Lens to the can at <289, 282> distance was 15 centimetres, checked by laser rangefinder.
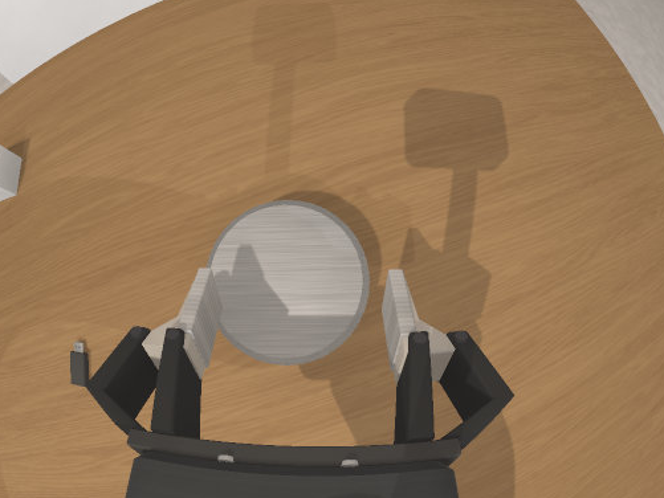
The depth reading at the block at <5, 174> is 17.5 centimetres.
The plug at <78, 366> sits 16.2 centimetres from the camera.
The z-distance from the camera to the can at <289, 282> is 15 centimetres.
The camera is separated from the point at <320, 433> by 16.6 centimetres.
